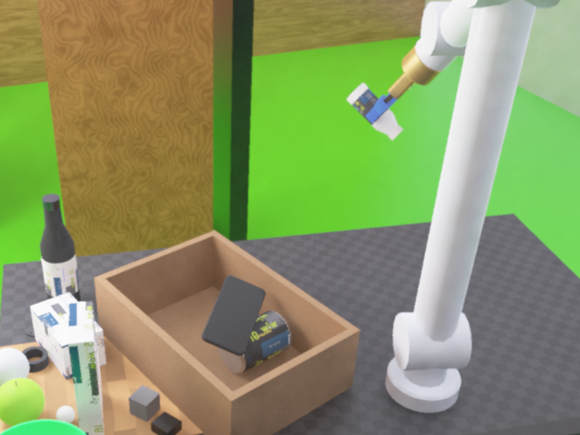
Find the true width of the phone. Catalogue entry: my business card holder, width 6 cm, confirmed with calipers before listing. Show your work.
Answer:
Depth ~ 127.0 cm
Edges: (213, 306), (254, 324)
Size in the image = sqrt((254 - 213)**2 + (324 - 306)**2) = 45 px
Focal length ~ 760 px
Real size = depth * size in the image / focal length = 127.0 * 45 / 760 = 7.5 cm
